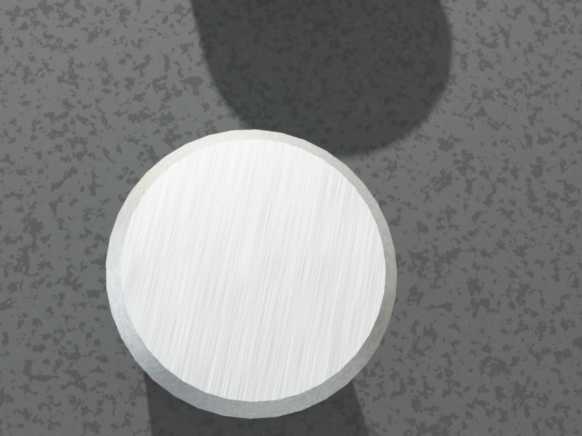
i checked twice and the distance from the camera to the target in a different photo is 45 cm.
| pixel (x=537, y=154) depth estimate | 32 cm |
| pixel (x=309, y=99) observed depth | 31 cm |
